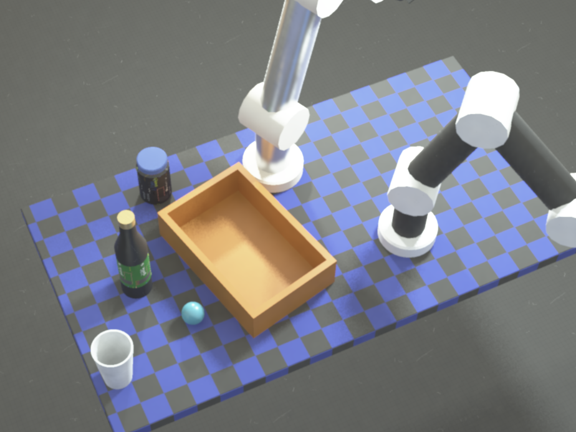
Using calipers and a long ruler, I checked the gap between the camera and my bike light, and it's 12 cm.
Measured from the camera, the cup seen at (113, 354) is 208 cm away.
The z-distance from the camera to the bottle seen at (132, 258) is 208 cm.
